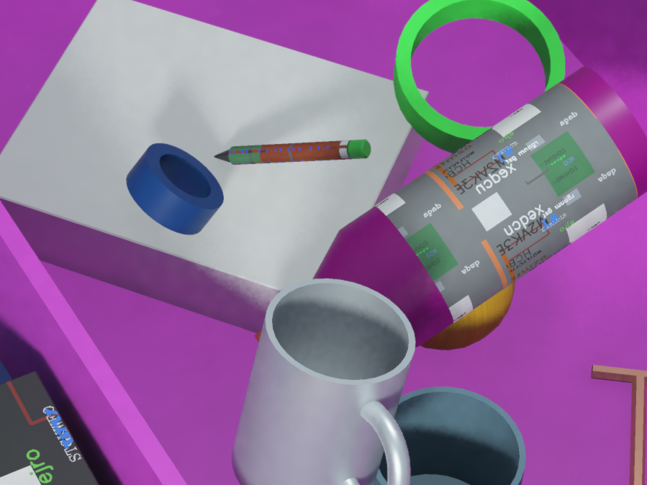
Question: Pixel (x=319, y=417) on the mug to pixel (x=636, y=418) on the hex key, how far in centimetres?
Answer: Around 24.9 centimetres

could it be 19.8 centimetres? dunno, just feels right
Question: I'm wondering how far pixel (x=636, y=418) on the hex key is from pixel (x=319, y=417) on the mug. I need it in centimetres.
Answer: Around 24.9 centimetres

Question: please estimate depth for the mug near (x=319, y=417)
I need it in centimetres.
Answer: Around 103.9 centimetres

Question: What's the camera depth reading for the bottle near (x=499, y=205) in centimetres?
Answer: Around 113.6 centimetres

